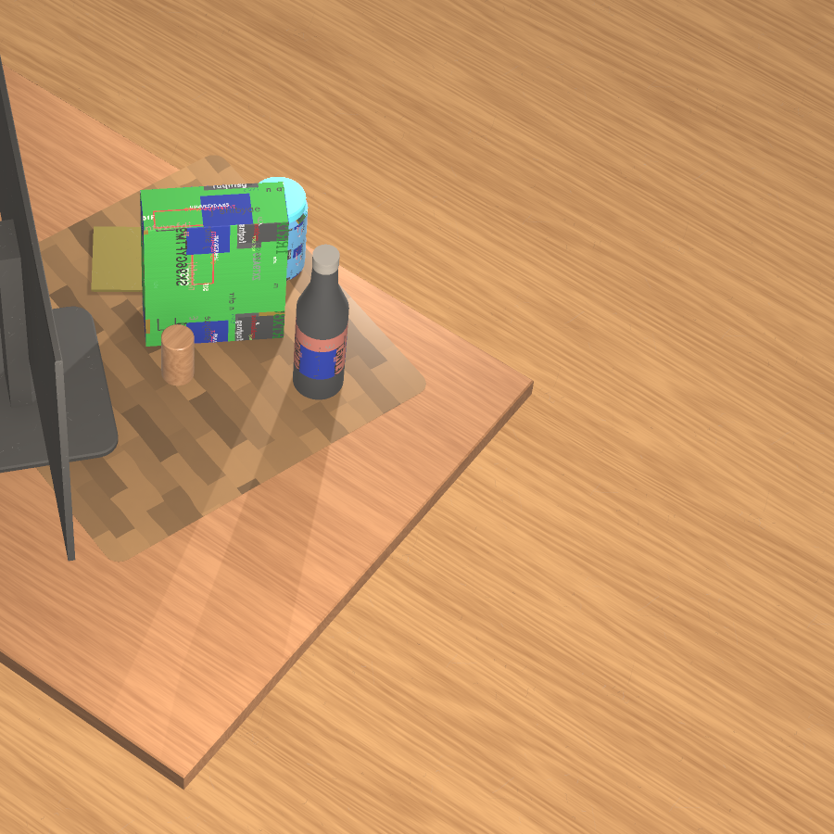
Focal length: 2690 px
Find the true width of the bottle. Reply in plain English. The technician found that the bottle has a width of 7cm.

The bottle measures 7cm across.

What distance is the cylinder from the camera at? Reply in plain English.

Seen from the camera, the cylinder lies at a depth of 369cm.

